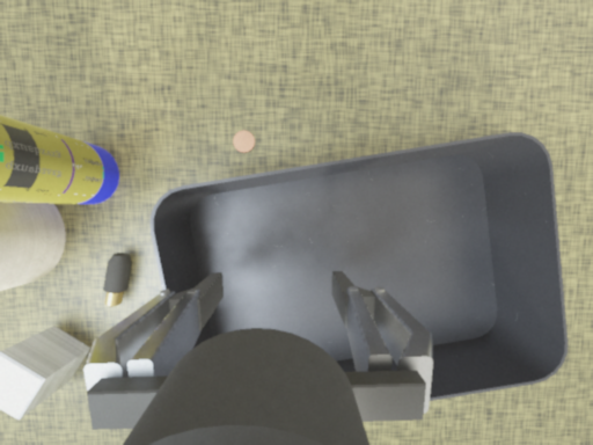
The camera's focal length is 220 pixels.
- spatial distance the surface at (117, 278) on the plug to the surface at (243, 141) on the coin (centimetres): 15.1
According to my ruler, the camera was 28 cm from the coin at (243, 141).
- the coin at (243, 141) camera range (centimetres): 28
